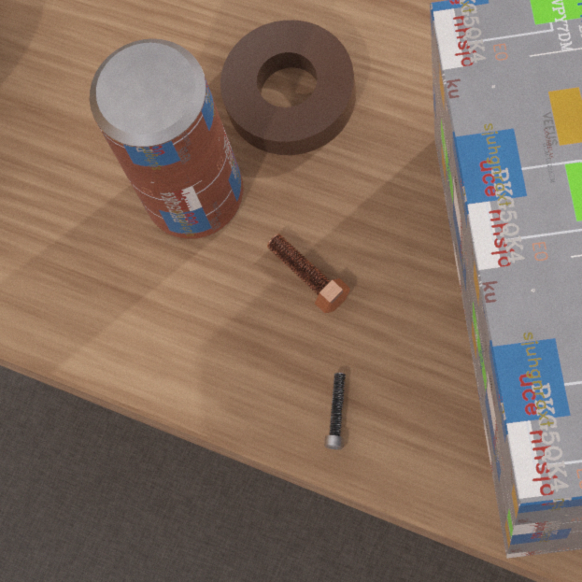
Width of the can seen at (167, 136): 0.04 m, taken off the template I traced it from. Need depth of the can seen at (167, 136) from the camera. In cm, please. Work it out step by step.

True size = 4.0 cm (given)
Opposite edges: (116, 158), (221, 120)
Size in pixels = sqrt((221 - 116)^2 + (158 - 120)^2) = 112 px
Focal length: about 1450 px
Depth = focal length * true size / size in pixels = 1450 * 4.0 / 112 = 51.8 cm
